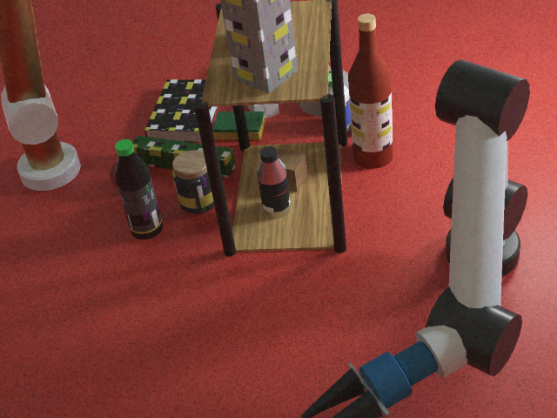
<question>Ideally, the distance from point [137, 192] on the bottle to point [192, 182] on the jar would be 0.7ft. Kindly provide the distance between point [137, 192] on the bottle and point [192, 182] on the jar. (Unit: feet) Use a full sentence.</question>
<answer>Taking depth into account, point [137, 192] on the bottle and point [192, 182] on the jar are 0.3ft apart.</answer>
